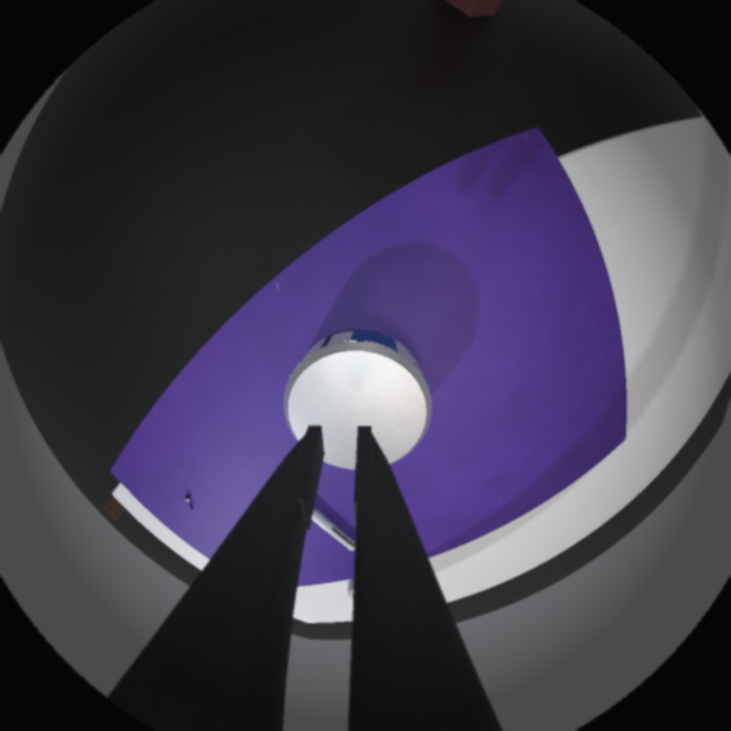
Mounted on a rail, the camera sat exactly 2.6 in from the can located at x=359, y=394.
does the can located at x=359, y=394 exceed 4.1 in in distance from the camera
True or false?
false
